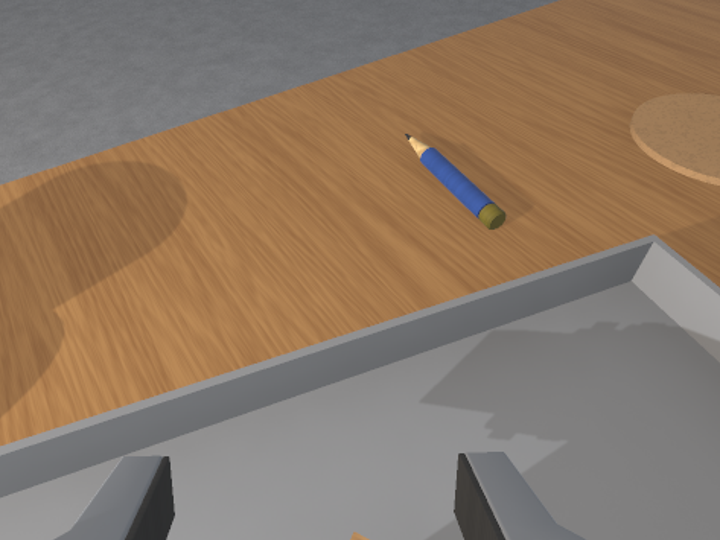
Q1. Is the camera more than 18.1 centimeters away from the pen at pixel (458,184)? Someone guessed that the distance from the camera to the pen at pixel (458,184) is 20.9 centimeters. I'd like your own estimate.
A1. Yes.

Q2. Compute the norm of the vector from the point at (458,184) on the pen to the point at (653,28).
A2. 27.8 centimeters.

